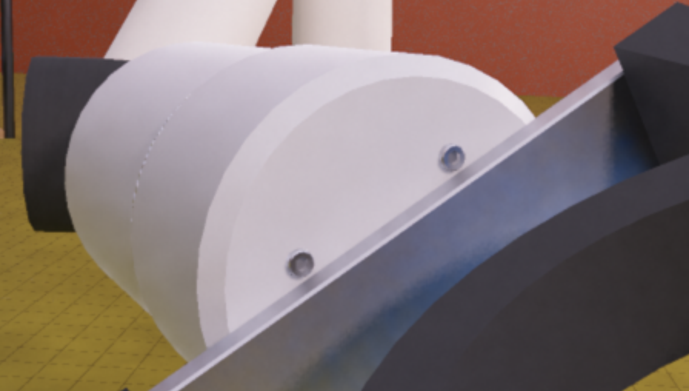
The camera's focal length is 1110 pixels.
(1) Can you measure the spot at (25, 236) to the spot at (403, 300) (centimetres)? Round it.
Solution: 91
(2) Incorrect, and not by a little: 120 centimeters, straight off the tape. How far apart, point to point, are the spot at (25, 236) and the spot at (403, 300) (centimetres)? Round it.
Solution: 120
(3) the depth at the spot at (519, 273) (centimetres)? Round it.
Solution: 21
